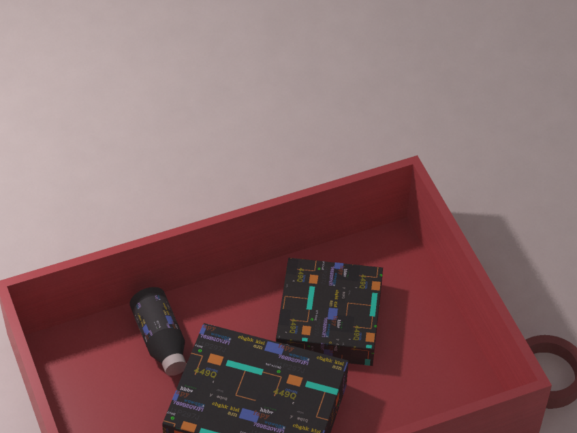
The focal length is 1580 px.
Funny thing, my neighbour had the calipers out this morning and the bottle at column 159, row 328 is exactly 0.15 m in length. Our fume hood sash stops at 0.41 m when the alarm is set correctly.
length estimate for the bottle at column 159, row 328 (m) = 0.15
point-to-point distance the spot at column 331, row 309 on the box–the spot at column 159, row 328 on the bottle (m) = 0.27
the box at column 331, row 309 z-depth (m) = 2.49
